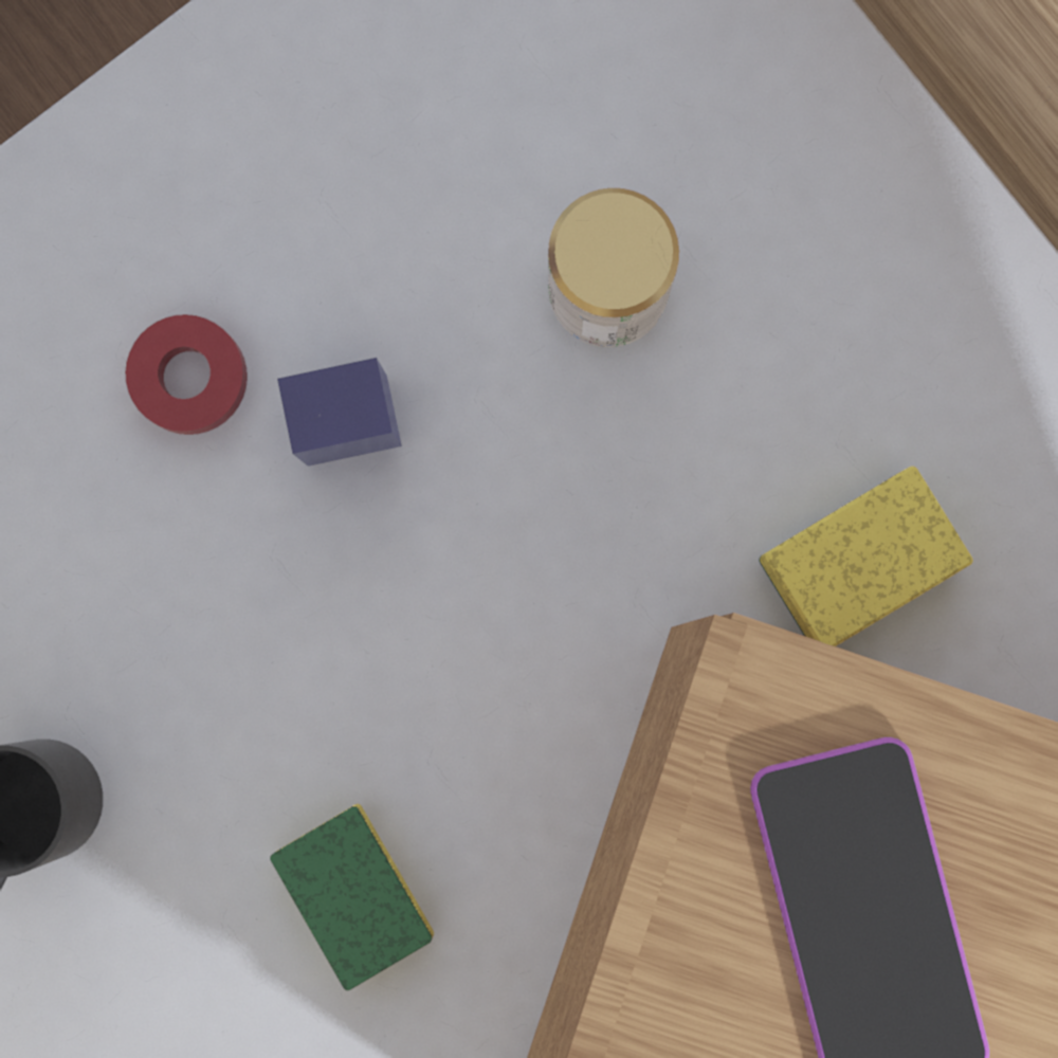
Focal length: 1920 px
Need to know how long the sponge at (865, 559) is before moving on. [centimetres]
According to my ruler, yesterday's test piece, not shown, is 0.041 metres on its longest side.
10.8 centimeters
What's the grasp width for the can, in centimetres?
7.2 centimeters
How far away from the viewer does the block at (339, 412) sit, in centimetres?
111 centimeters
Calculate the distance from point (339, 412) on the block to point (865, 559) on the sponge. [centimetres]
32.1 centimeters
